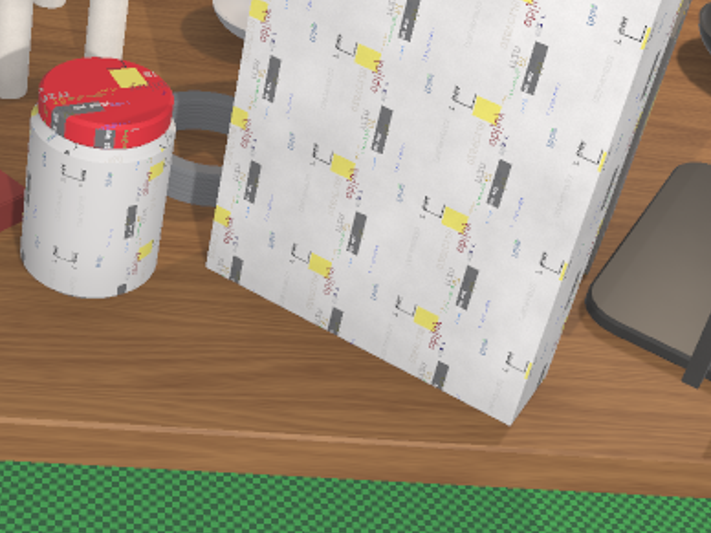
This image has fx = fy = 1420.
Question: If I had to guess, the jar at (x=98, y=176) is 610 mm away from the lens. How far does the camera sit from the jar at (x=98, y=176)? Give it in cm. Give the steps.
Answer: Real span ≈ 7.2 cm
Opposite edges: (28, 169), (166, 186)
Span in pixels = √((166 − 28)² + (186 − 169)²) = 139 px
Depth = focal length × real span / span in pixels = 1420 × 7.2 / 139 = 73.6 cm
